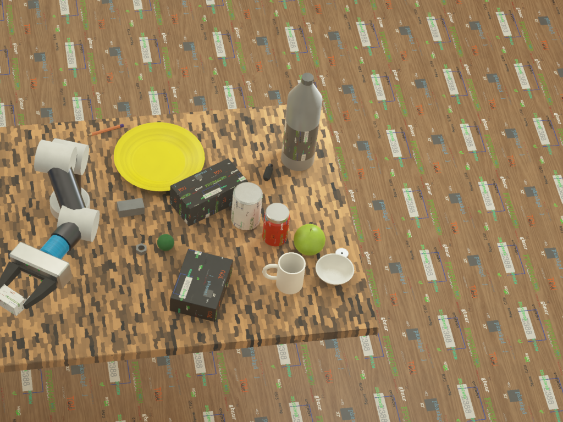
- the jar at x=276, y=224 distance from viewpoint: 4.37m.
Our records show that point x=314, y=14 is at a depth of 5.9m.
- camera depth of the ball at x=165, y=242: 4.31m.
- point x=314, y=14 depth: 5.9m.
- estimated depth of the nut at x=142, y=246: 4.33m.
